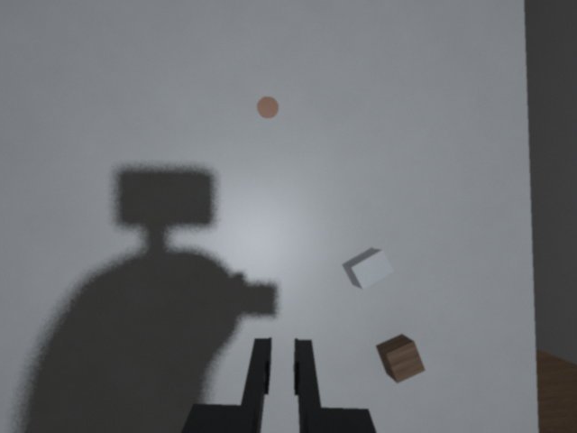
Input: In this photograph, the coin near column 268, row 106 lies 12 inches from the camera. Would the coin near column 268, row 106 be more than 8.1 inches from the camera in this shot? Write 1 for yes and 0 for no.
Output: 1
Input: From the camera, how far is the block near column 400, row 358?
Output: 11.5 inches.
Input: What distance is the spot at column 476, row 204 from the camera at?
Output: The depth is 12.8 inches.
